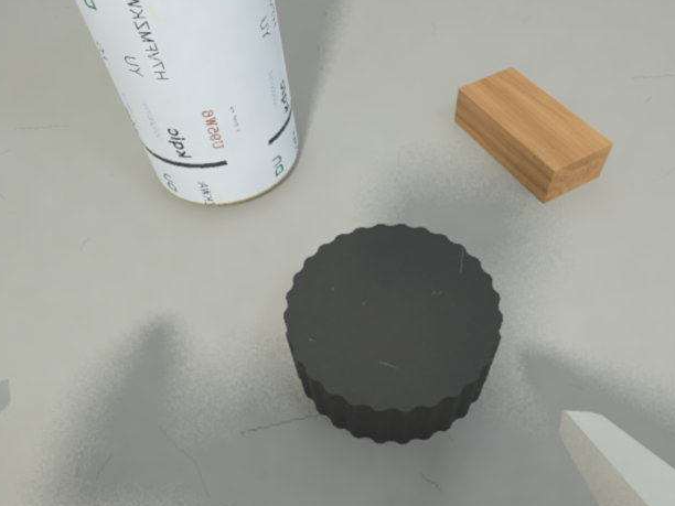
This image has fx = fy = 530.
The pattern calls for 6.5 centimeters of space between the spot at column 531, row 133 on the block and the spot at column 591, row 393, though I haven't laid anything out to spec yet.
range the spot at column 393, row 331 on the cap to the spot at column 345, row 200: 7 centimeters
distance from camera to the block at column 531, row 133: 17.9 centimeters
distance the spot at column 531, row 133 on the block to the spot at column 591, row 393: 8.7 centimeters
